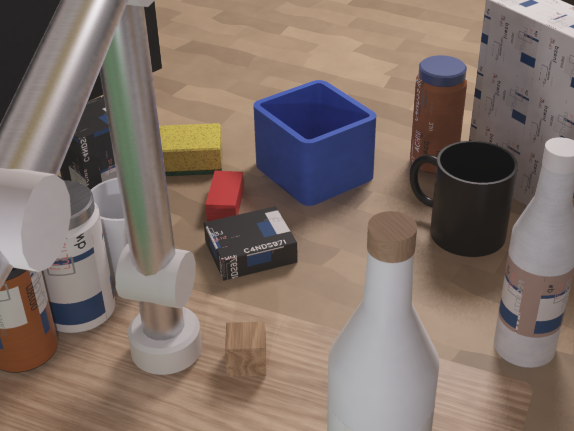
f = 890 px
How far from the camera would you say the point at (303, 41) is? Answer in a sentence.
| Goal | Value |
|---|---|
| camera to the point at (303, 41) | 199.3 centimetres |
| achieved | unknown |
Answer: Relative to the camera, the point at (303, 41) sits at a depth of 143 centimetres.
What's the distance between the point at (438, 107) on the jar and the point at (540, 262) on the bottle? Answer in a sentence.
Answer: Taking depth into account, the point at (438, 107) on the jar and the point at (540, 262) on the bottle are 33 centimetres apart.
